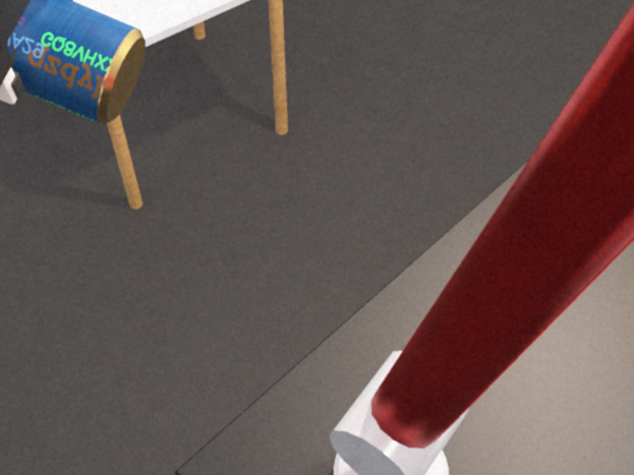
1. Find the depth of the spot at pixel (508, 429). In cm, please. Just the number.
80.7
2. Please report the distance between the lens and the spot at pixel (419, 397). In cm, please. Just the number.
55.8
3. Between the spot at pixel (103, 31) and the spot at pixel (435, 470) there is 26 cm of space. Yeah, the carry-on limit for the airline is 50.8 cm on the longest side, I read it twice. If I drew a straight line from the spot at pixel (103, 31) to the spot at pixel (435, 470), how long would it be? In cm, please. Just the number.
26
